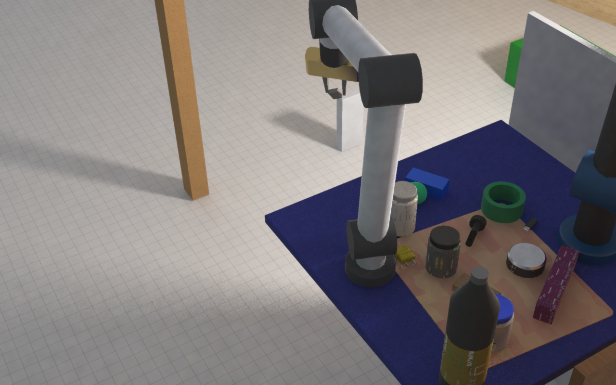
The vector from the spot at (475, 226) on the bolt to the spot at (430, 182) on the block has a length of 0.18 m.
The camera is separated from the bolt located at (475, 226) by 1.86 m.
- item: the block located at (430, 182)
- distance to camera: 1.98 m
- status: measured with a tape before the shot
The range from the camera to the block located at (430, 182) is 1.98 m.
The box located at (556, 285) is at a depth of 1.69 m.
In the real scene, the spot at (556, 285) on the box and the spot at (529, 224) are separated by 0.23 m, point to point.
